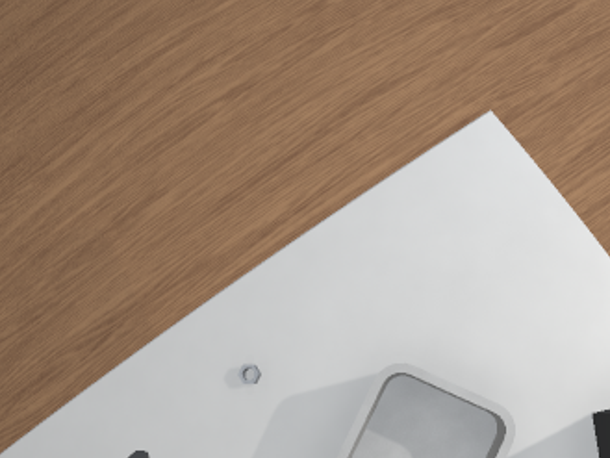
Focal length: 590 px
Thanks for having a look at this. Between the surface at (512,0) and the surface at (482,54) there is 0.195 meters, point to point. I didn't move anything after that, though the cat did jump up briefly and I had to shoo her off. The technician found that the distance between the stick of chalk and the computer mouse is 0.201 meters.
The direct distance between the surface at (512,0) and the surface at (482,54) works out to 0.195 meters.
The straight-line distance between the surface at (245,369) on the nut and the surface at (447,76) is 1.056 meters.
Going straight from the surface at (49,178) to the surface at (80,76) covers 0.302 meters.
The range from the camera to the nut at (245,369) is 0.487 meters.
